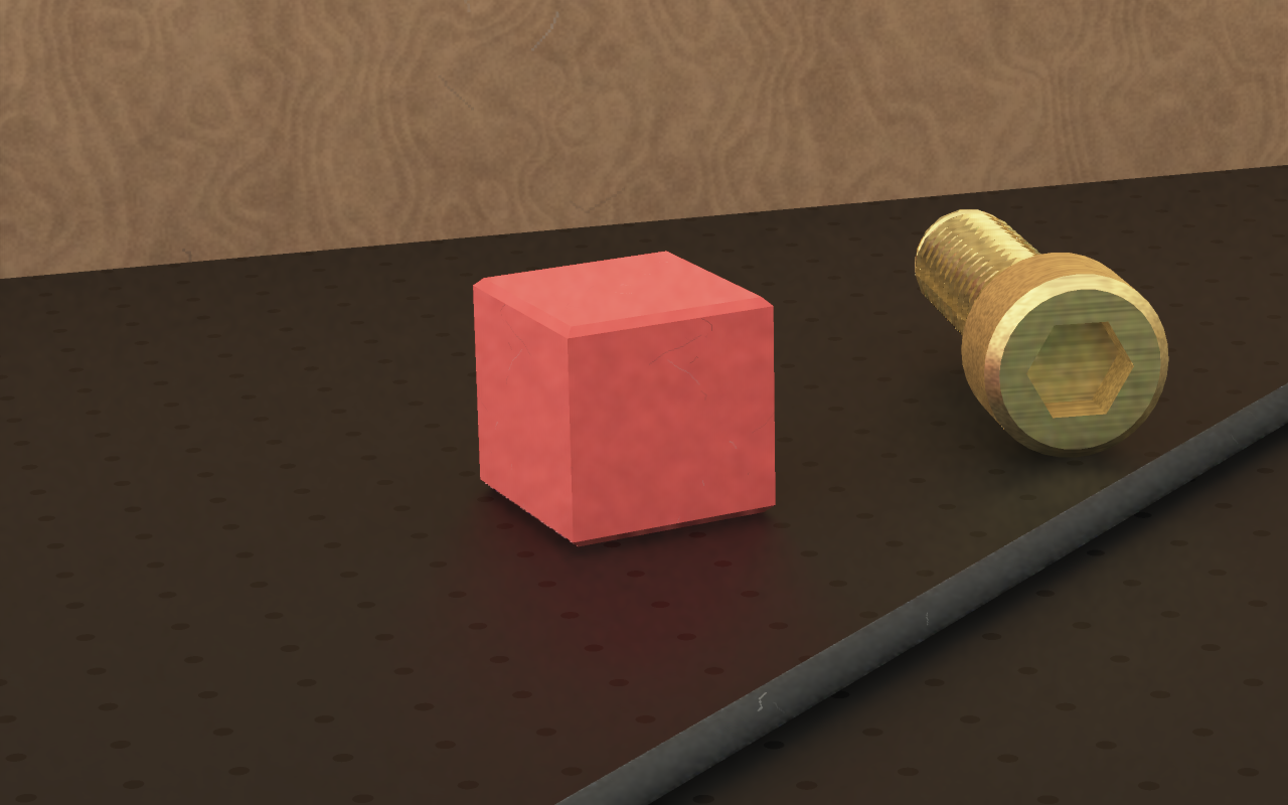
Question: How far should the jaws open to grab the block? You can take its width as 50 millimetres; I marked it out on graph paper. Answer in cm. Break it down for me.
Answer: Actual span = 5.0 cm (your figure)
Answer: 5.0 cm
